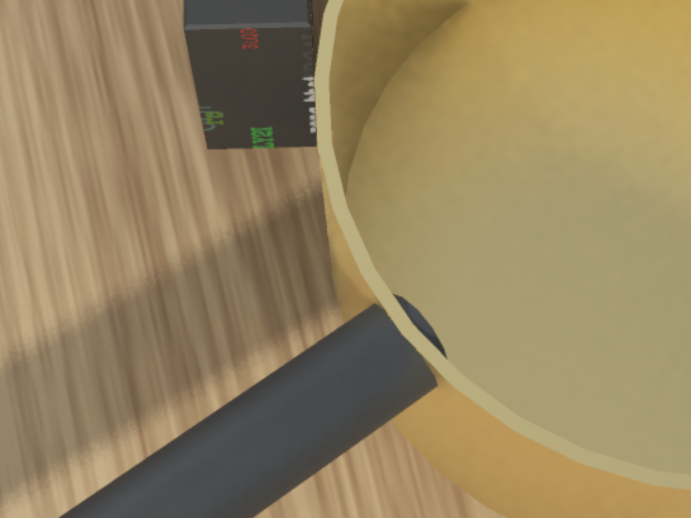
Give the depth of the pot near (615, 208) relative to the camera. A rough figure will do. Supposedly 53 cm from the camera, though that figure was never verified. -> ~48 cm
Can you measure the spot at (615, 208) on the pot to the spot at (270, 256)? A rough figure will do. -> ~9 cm
